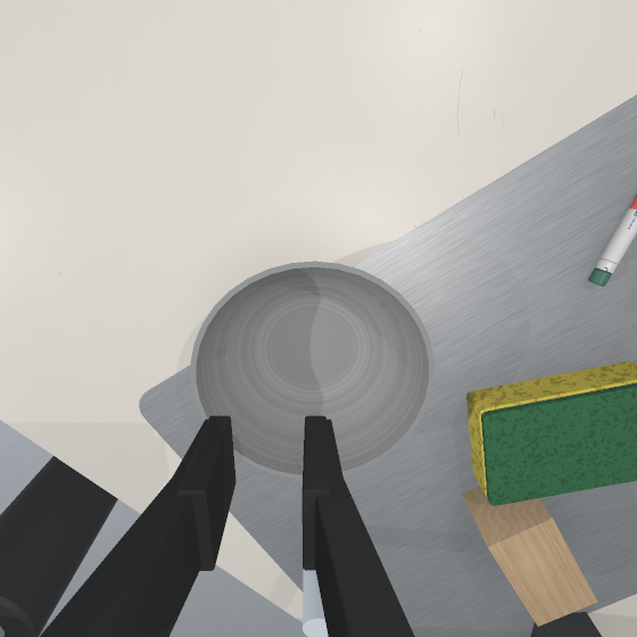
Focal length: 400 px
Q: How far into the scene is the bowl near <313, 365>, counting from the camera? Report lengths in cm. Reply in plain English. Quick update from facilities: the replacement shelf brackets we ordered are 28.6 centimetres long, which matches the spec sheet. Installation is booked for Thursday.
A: It's roughly 26.4 cm from the lens.
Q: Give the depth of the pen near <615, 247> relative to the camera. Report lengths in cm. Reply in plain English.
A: Maybe 23.9 cm.
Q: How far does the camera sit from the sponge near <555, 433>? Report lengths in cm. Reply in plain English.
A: 25.4 cm from the camera.
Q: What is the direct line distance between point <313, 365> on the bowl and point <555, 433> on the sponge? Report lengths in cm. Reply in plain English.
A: Just about 15.9 cm.
